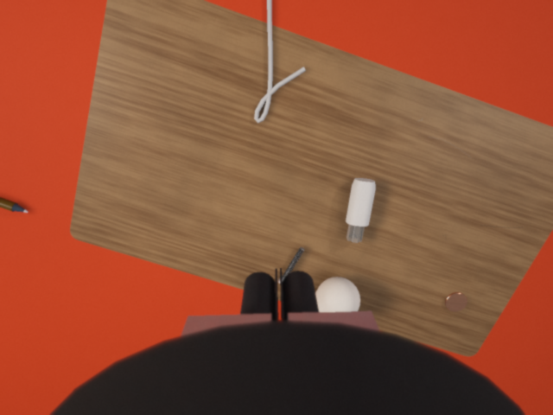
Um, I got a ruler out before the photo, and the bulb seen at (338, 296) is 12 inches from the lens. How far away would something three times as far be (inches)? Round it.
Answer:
36 inches
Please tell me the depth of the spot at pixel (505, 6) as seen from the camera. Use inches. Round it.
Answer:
11 inches
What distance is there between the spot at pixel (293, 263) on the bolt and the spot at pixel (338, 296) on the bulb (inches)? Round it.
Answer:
2 inches
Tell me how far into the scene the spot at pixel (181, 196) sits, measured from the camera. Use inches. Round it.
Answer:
12 inches
